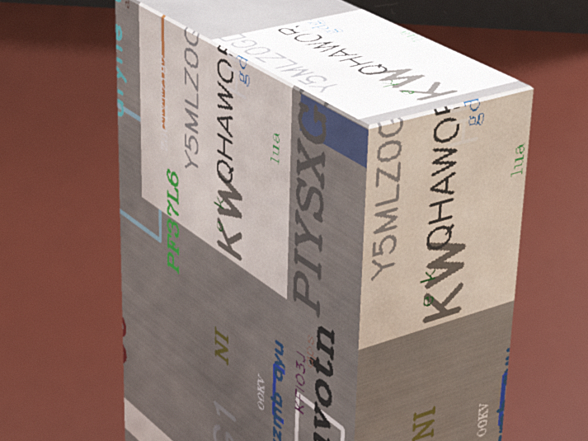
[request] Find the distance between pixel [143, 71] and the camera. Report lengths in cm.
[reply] 58.6 cm
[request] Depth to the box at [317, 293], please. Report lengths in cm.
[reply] 52.5 cm
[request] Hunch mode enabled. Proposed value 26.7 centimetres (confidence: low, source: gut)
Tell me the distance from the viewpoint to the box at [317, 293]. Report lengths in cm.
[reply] 52.5 cm
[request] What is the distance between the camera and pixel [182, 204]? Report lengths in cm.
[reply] 58.4 cm
